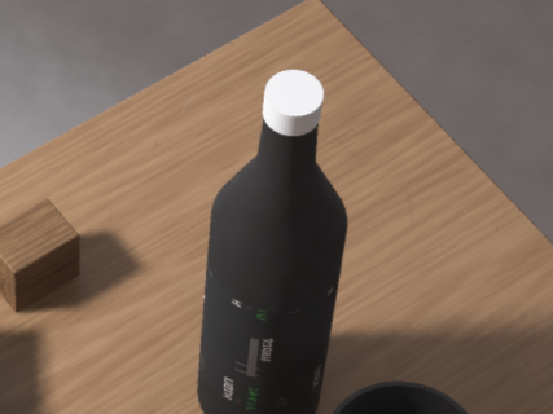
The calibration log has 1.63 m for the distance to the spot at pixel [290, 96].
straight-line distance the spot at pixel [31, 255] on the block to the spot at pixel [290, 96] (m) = 0.38
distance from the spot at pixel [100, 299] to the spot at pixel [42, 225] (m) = 0.08
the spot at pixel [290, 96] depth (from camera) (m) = 1.63
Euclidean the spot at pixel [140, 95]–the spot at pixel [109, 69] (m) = 1.08
